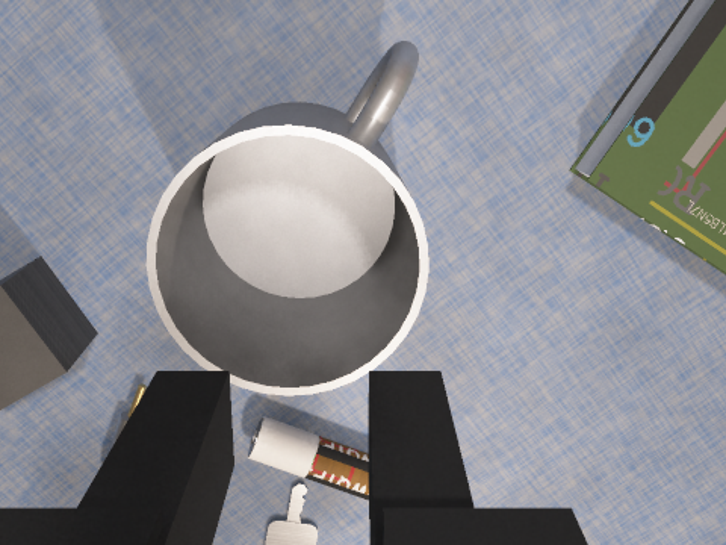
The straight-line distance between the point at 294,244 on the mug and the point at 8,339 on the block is 125 mm.
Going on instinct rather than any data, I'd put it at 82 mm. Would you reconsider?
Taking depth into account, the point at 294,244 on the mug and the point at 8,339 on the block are 125 mm apart.
